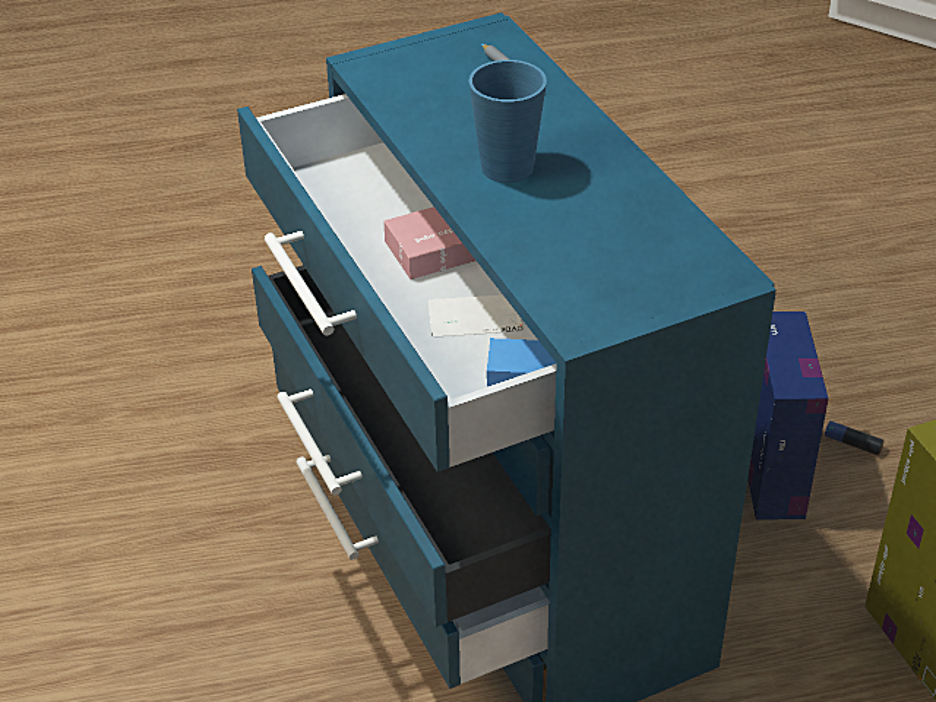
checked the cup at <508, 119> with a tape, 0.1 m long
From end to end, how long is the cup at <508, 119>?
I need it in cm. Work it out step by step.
Physical size = 10.0 cm, as given
There's nothing to calculate: the length is 10.0 cm.
